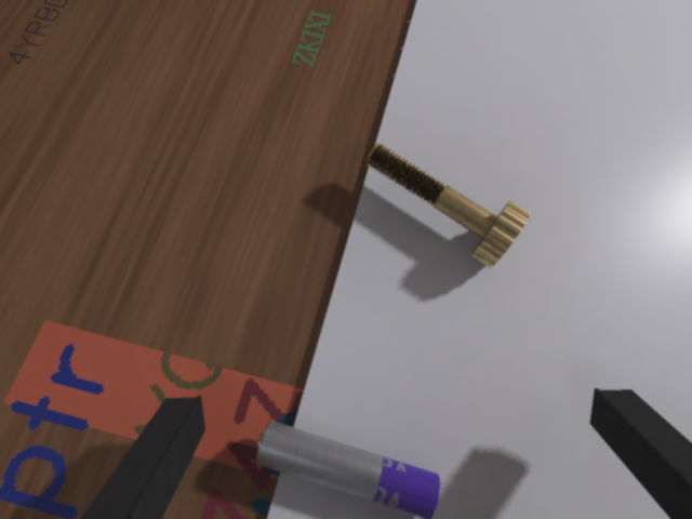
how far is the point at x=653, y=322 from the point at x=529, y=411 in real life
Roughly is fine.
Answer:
That's roughly 5 centimeters.
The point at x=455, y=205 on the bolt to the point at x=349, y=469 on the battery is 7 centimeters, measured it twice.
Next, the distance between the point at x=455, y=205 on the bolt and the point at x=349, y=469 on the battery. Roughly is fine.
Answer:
The answer is 7 centimeters.
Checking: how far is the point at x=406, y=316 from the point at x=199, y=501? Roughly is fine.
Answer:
It comes to 7 centimeters.
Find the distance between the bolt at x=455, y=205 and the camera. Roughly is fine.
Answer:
Depth: 12 centimeters.
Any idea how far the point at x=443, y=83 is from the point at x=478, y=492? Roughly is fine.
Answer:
I get 12 centimeters.
